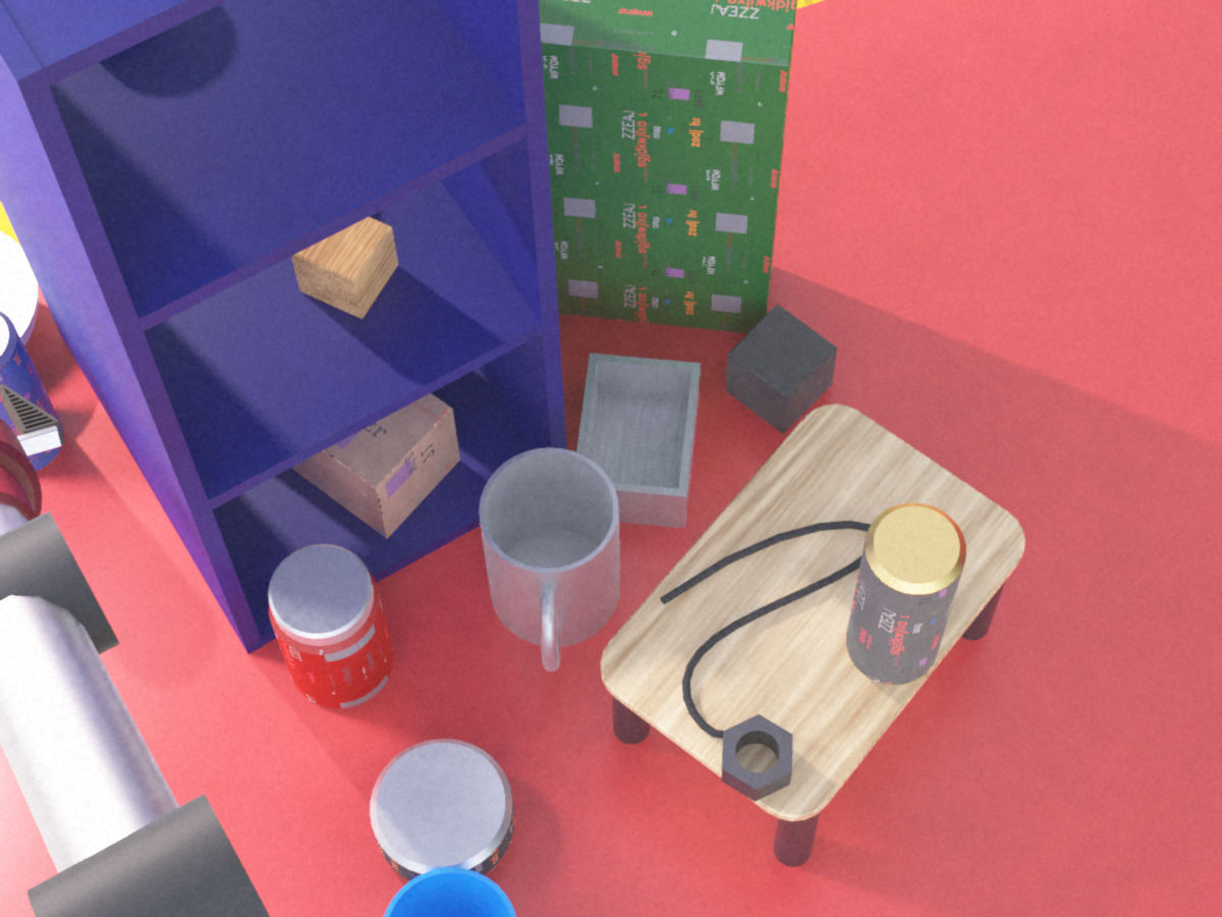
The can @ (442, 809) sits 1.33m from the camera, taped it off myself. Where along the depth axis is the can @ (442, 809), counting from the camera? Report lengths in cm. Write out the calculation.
Depth = 133.0 cm, as given
Answer: 133.0 cm
